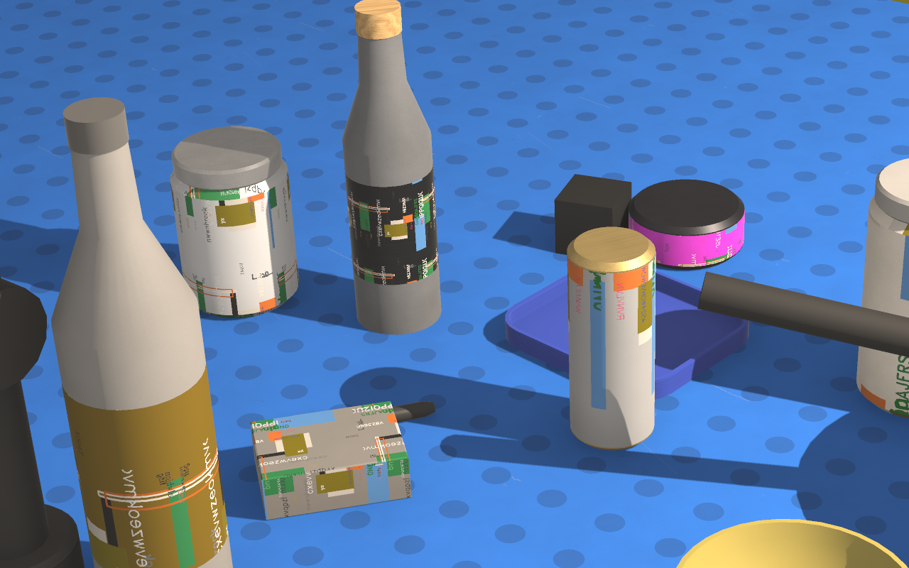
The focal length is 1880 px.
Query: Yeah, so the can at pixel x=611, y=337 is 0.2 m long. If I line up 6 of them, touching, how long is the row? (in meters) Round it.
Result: 1.2
